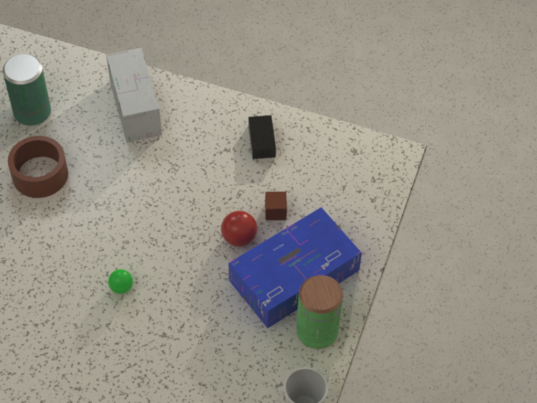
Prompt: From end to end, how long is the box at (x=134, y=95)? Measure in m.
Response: 0.16 m

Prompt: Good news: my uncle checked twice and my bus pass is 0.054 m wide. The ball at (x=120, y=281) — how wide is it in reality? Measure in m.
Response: 0.04 m

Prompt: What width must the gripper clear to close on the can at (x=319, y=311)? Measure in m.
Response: 0.06 m

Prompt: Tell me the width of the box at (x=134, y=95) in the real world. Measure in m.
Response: 0.07 m

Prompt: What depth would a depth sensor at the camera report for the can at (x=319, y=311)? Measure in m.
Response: 1.83 m

